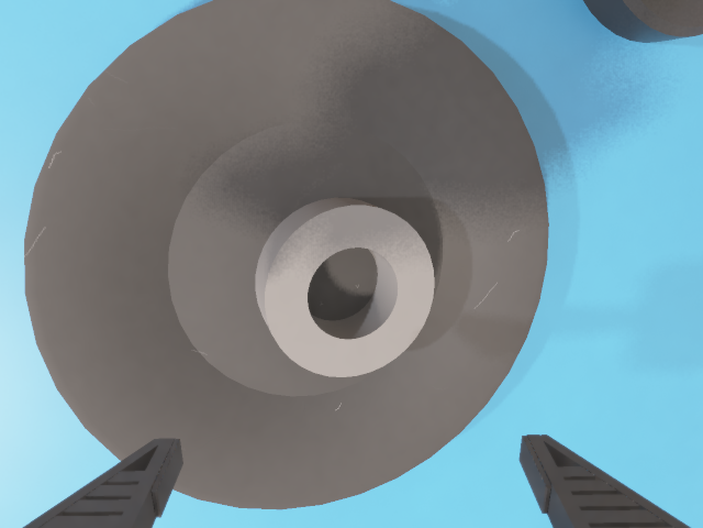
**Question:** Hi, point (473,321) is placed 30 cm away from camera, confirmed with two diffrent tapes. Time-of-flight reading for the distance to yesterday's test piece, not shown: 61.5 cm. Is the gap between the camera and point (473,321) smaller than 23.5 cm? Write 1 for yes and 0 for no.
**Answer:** 0

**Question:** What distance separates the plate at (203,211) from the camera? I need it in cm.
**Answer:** 24.9 cm

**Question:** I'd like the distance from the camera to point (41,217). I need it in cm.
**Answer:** 21.2 cm

